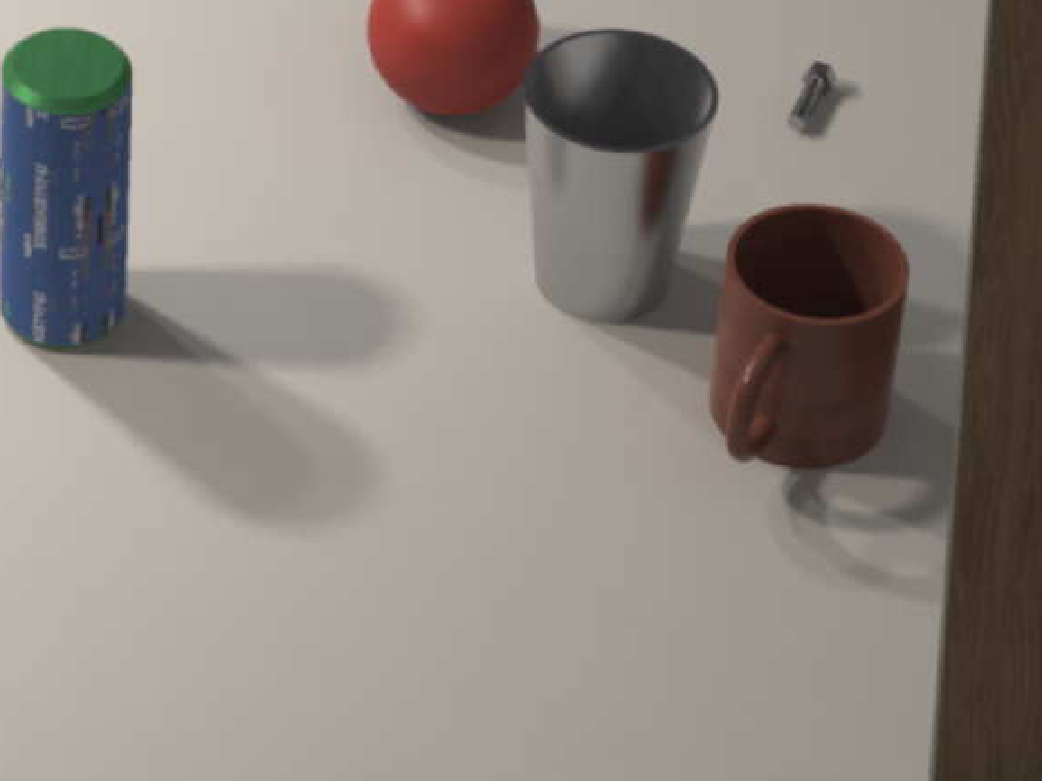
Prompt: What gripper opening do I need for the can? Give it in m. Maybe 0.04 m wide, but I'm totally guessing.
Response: 0.05 m

